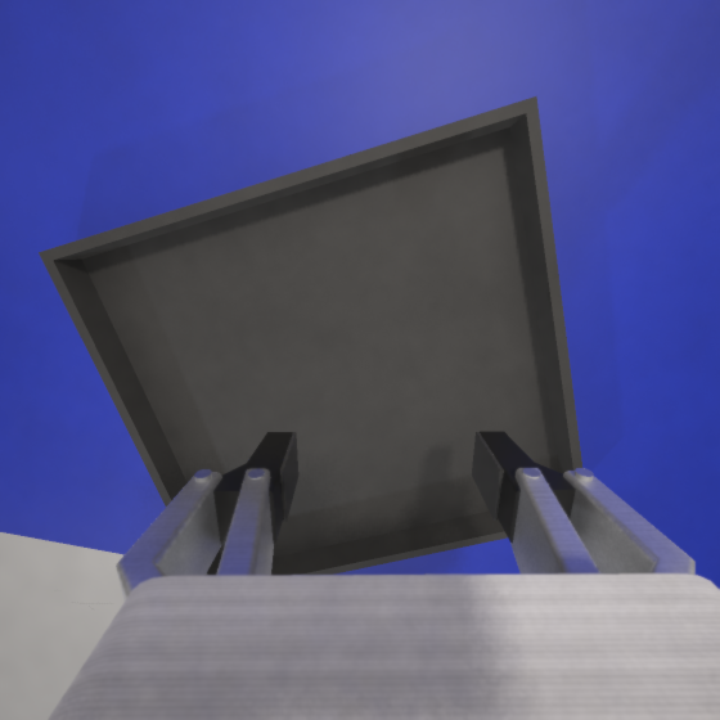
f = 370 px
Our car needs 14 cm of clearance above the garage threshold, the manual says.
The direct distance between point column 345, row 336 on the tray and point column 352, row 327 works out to 0.6 cm.
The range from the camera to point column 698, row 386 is 18 cm.
